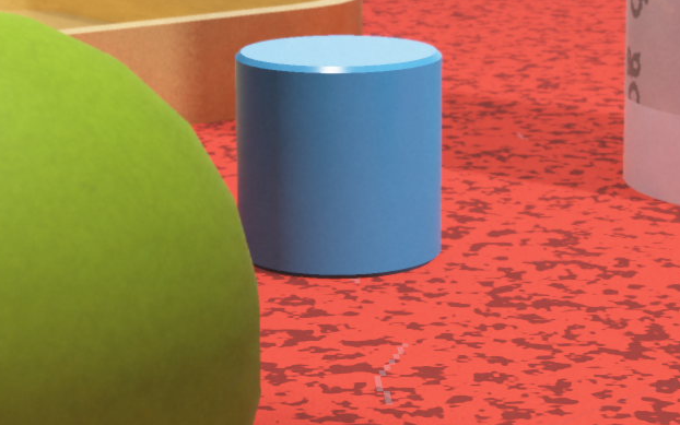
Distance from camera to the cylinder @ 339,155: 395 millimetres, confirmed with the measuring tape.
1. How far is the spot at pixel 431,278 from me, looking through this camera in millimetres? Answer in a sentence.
Along the camera's viewing axis, the spot at pixel 431,278 is 402 millimetres out.
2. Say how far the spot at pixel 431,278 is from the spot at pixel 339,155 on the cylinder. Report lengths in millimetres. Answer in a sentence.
A string stretched from the spot at pixel 339,155 on the cylinder to the spot at pixel 431,278 would measure 30 millimetres.
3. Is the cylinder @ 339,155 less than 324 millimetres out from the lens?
No.
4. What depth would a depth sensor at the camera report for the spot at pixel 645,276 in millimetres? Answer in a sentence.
Seen from the camera, the spot at pixel 645,276 lies at a depth of 402 millimetres.
